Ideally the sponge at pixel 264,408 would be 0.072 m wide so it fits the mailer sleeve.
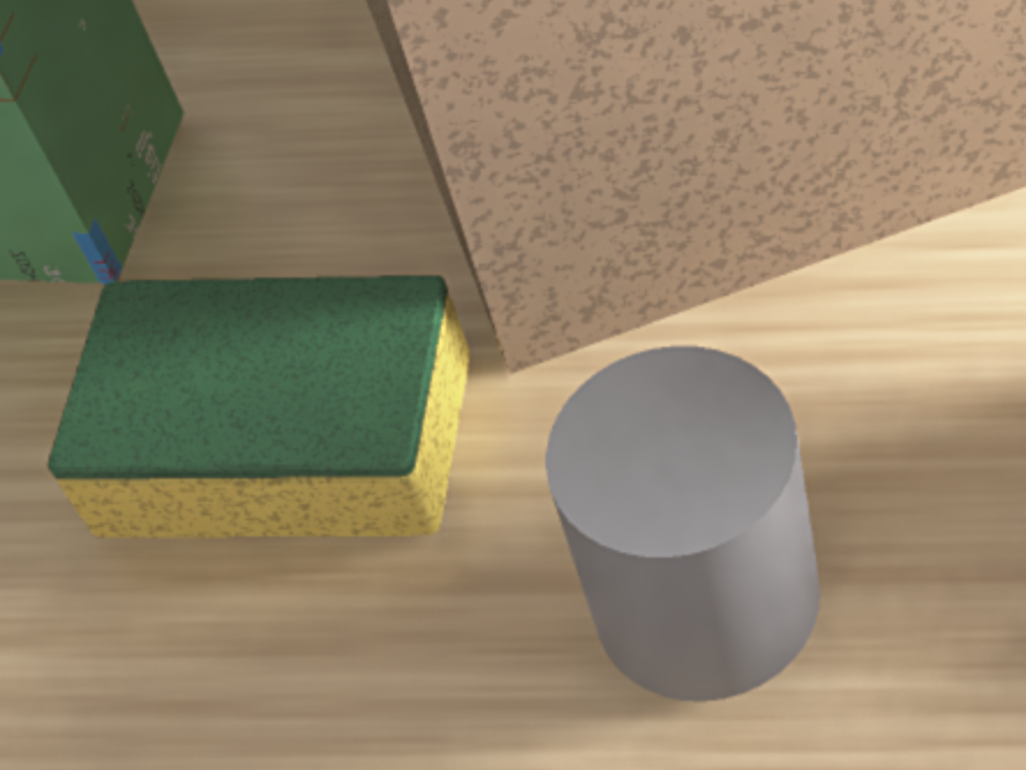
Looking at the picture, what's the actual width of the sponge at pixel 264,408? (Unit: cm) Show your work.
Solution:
Depth ≈ 59.2 cm
Endpoints: (257, 279), (259, 536)
Size in the image = √((259 − 257)² + (536 − 279)²) = 257 px
Focal length ≈ 2080 px
Physical size = depth × size in the image / focal length = 59.2 × 257 / 2080 = 7.3 cm
